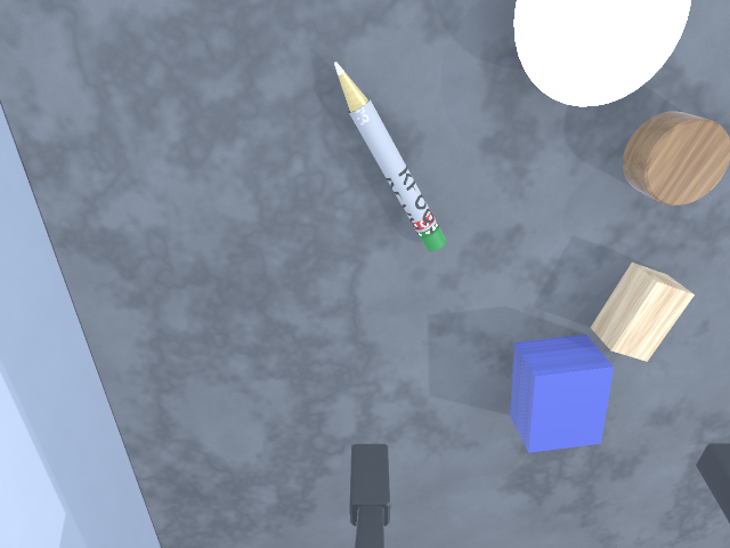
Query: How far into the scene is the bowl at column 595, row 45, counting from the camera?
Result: About 12.4 inches.
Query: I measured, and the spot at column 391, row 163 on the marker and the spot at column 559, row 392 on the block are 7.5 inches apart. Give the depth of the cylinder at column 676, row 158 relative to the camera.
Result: About 11.9 inches.
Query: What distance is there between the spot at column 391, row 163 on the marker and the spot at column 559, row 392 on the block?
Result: 7.5 inches.
